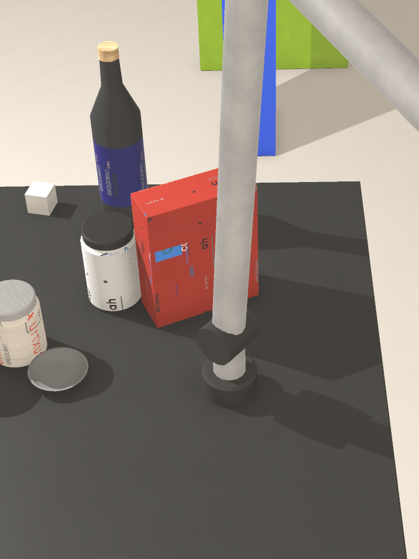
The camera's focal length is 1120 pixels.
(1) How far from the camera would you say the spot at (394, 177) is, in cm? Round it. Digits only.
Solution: 331
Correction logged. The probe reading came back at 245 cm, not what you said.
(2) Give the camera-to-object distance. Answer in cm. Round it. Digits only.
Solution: 245
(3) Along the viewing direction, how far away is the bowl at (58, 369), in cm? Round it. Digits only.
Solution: 114
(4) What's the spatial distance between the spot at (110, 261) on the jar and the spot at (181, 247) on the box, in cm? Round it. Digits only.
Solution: 8
